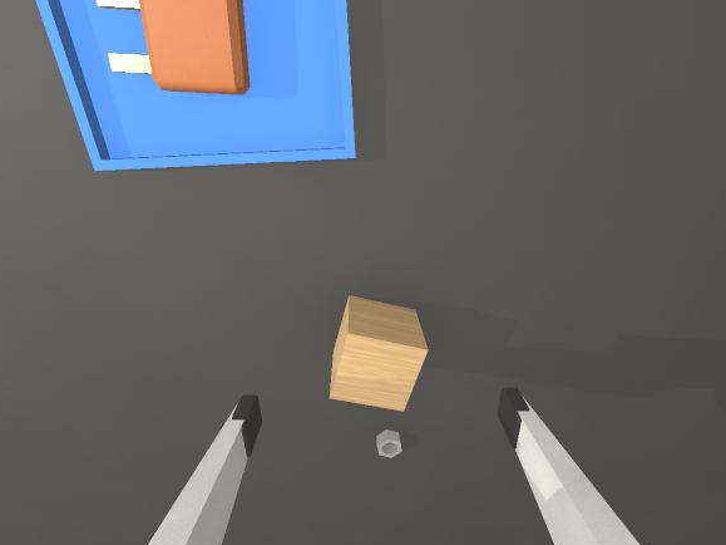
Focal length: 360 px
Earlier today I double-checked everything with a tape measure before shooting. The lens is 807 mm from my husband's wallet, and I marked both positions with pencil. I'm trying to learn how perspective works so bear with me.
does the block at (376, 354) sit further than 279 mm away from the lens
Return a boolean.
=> False
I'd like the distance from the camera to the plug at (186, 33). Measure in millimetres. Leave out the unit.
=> 144
